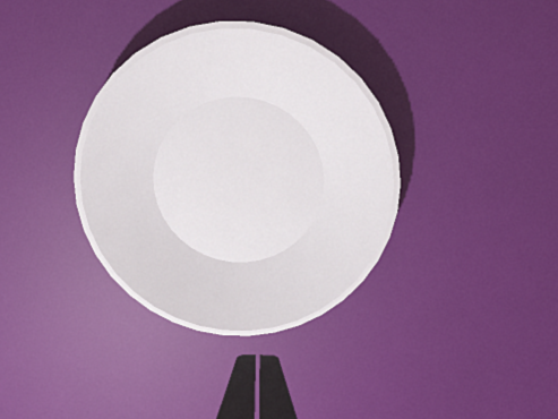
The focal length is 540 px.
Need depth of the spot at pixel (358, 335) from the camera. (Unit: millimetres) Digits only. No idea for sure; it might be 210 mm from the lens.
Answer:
315
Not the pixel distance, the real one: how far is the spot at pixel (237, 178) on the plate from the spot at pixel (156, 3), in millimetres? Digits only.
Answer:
93
